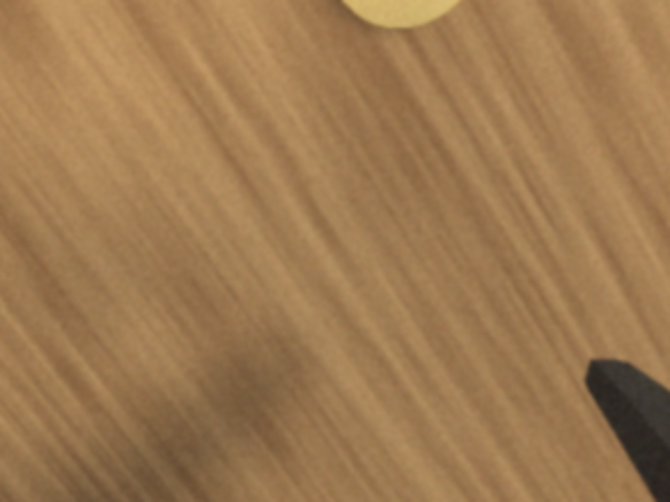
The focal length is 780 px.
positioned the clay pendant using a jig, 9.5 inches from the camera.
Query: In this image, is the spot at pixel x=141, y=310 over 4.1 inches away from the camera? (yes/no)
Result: yes
